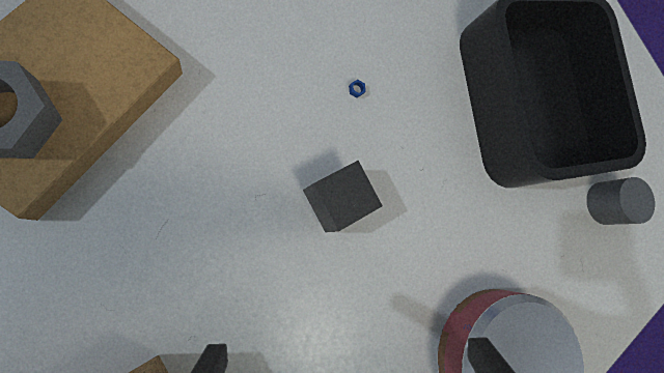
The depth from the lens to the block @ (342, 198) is 209mm.
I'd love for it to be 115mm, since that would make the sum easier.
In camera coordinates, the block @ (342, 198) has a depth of 209mm.
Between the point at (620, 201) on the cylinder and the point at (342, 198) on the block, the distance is 205mm.
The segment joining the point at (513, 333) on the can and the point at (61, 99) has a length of 269mm.
